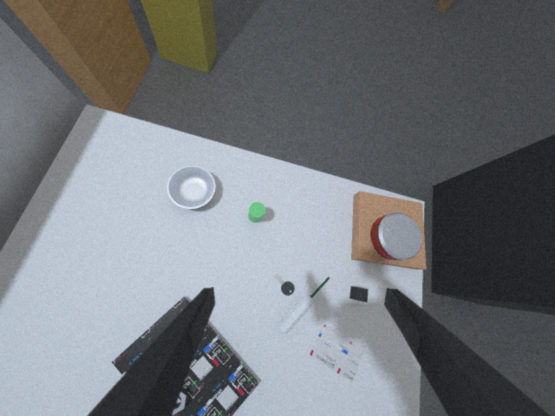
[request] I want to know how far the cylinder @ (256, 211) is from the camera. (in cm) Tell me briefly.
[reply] The depth is 37.7 centimeters.
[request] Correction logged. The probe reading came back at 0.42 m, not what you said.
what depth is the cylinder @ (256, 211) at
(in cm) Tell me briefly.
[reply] Based on your figure, 42 centimeters.
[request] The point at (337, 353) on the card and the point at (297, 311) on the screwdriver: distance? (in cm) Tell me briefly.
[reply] Straight line: 11.5 centimeters.
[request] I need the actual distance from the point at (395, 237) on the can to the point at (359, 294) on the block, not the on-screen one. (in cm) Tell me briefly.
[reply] It comes to 13.3 centimeters.
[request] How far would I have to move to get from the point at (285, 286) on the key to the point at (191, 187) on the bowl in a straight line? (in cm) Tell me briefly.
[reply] Straight line: 27.5 centimeters.
